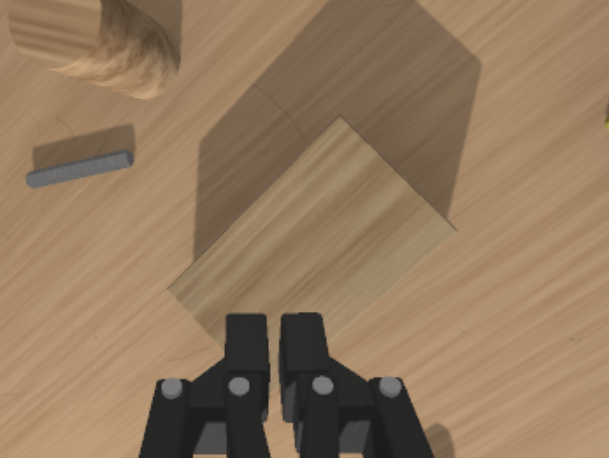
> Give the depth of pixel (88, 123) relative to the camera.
25.2 centimetres
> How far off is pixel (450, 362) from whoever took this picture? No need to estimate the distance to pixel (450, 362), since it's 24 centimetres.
24 centimetres
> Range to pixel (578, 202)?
22.8 centimetres
